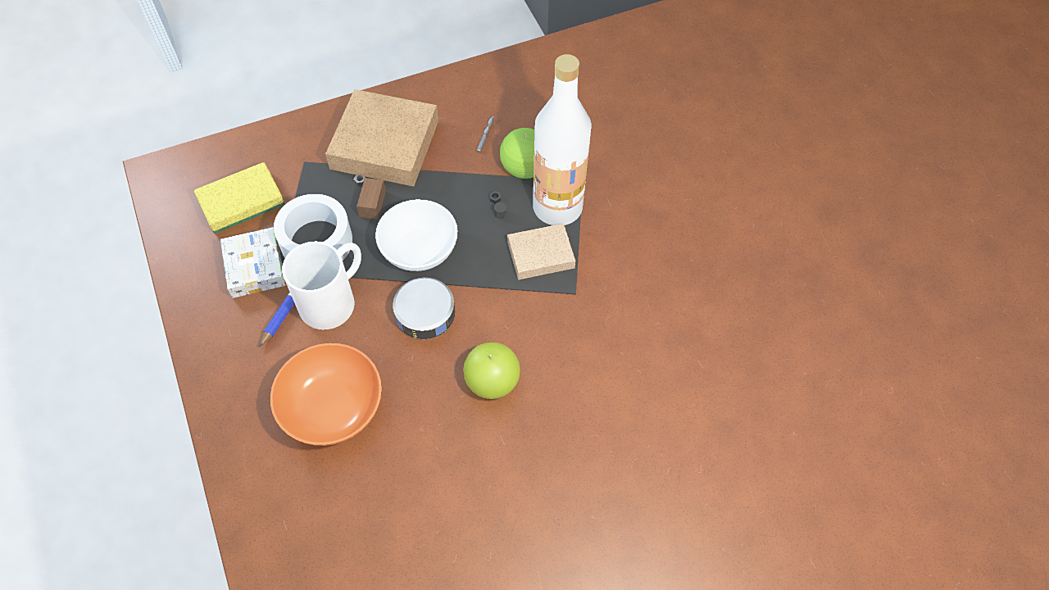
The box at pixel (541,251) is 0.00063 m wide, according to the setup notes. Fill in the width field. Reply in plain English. I think there's been a mix-up: it looks like 0.09 m, not 0.00063 m.
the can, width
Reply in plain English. Close to 0.08 m.
